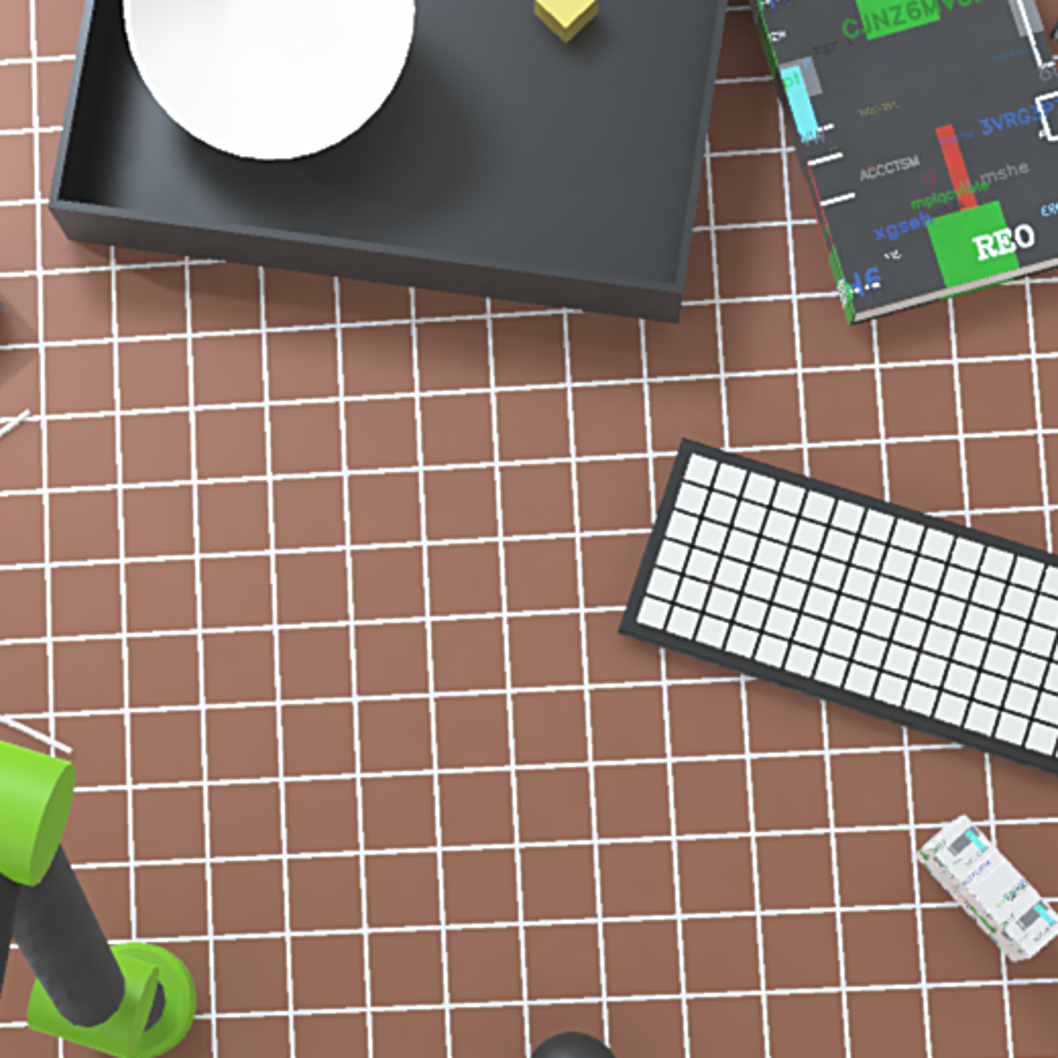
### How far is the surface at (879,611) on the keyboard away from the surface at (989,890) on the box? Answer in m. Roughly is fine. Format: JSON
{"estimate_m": 0.2}

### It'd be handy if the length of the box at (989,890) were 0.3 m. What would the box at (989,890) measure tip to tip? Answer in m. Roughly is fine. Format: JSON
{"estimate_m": 0.1}

